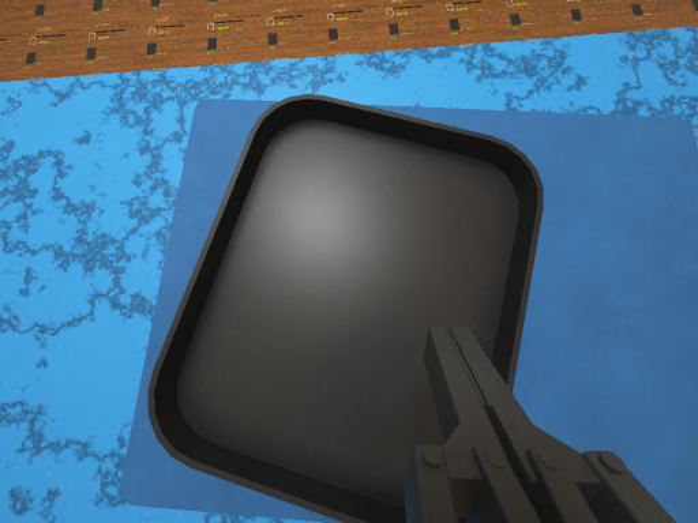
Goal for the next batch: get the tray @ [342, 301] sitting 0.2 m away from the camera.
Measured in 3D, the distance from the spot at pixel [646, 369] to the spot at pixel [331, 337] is 0.25 m.
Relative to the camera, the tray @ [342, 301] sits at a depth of 0.22 m.
